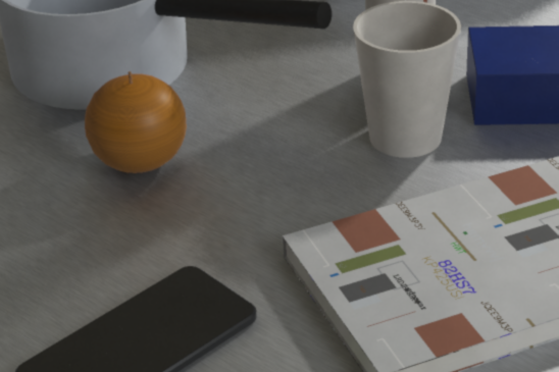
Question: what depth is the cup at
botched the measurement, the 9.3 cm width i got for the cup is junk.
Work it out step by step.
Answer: True span ≈ 7.2 cm
Opposite edges: (361, 70), (450, 86)
Span in the image = √((450 - 361)² + (86 - 70)²) = 90 px
Focal length ≈ 1350 px
Distance from the camera = focal length × true span / span in the image = 1350 × 7.2 / 90 = 108.0 cm
